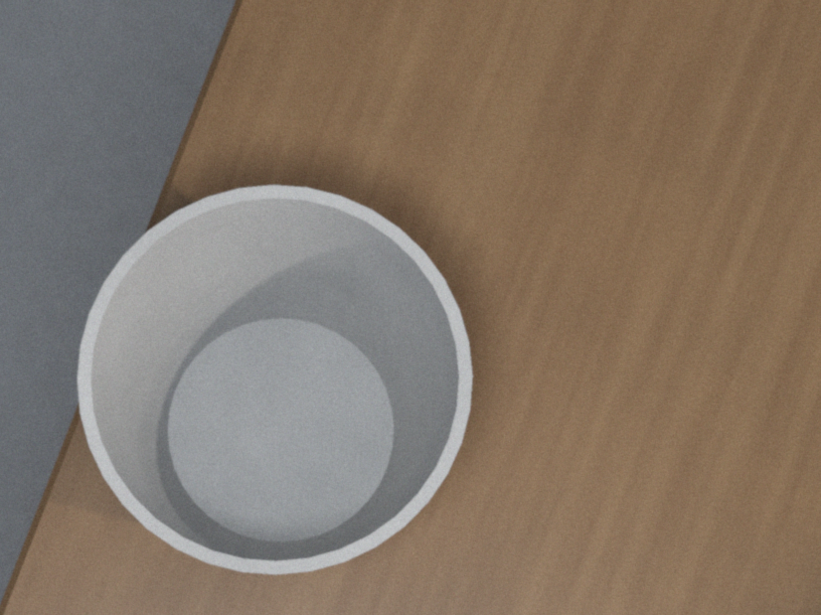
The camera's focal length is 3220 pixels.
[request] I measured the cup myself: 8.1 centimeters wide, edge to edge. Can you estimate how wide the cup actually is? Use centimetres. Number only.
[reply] 8.1
